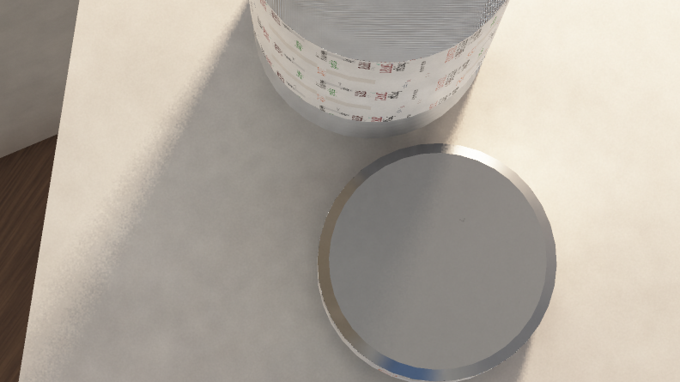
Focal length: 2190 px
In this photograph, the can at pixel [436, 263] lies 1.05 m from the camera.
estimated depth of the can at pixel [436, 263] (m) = 1.05
